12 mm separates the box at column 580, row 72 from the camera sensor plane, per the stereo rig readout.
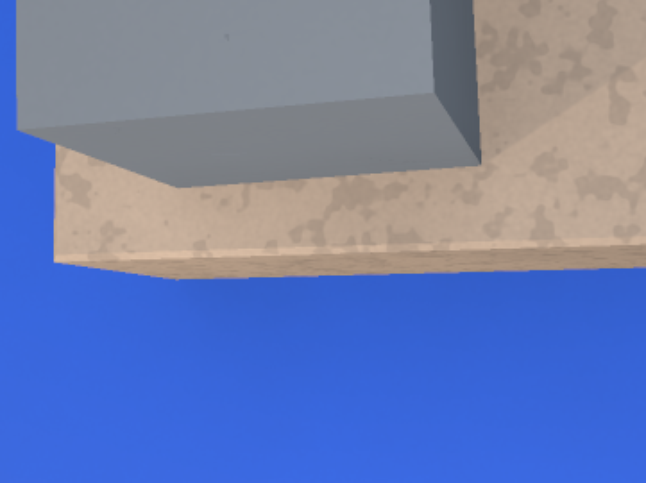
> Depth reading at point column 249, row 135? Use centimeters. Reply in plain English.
Point column 249, row 135 sits about 9.6 centimeters away.
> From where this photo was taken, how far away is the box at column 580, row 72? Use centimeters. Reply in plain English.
That 12 mm doesn't fit this picture. I'd estimate 11.5 centimeters.
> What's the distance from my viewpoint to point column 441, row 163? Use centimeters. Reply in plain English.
Approximately 11.4 centimeters.
